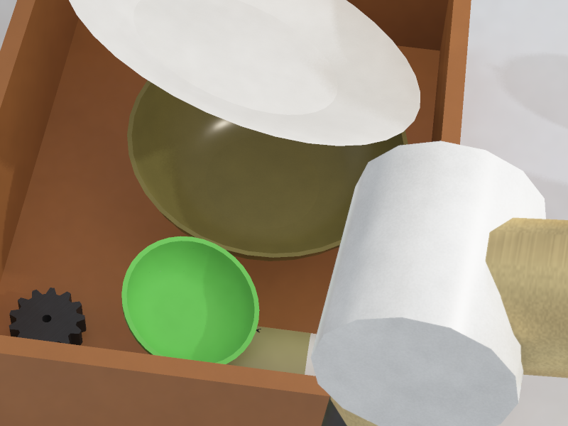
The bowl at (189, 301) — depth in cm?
95.1 cm.
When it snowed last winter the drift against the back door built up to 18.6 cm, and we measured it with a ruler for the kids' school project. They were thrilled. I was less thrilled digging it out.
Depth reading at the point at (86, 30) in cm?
118.7 cm.
